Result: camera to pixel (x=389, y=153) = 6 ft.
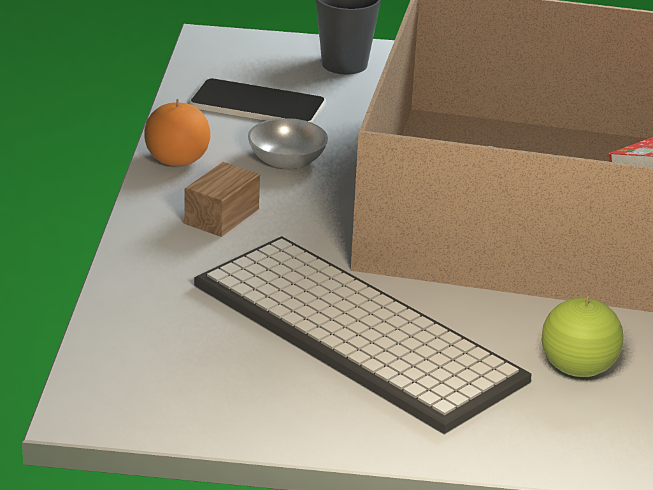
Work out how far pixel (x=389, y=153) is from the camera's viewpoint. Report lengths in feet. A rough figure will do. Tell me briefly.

According to the information above, 6 ft.

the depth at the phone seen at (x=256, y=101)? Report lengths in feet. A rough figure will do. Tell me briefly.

It's 7 ft away.

